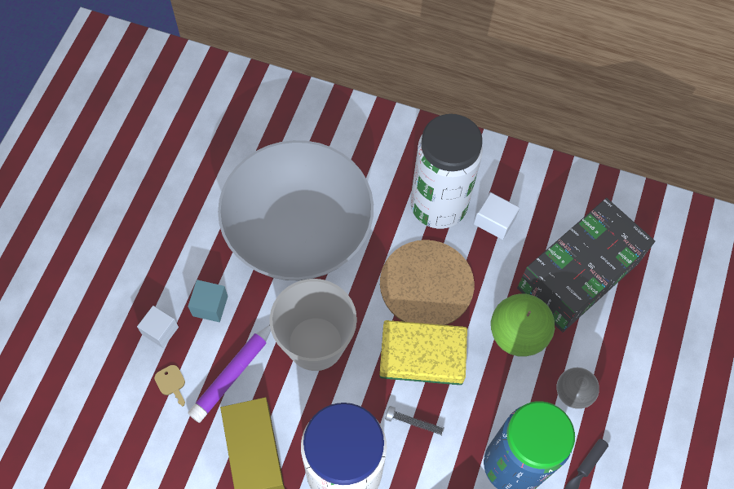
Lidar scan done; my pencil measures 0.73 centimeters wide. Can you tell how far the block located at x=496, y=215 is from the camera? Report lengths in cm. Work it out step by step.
Actual size ≈ 4.0 cm
Opposite edges: (480, 207), (512, 224)
Size in pixels = √((512 − 480)² + (224 − 207)²) = 36 px
Focal length ≈ 910 px
Distance from the camera = focal length × actual size / size in pixels = 910 × 4.0 / 36 = 101.1 cm
